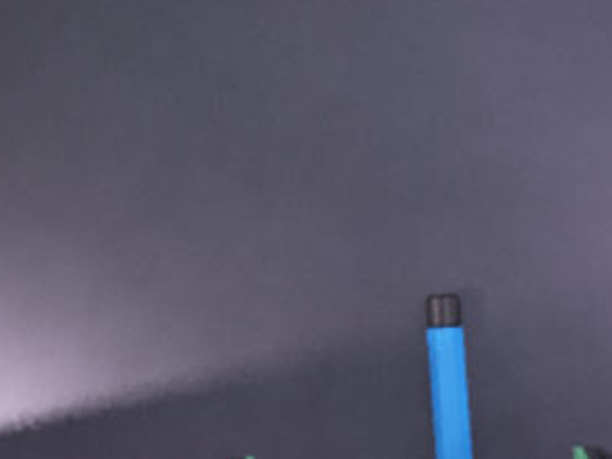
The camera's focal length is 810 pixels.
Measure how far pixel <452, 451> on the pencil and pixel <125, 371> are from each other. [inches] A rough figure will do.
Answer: 4 in
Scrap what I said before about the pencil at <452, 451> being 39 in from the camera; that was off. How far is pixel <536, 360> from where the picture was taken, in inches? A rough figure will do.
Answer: 8 in
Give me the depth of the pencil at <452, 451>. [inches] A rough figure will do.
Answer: 8 in
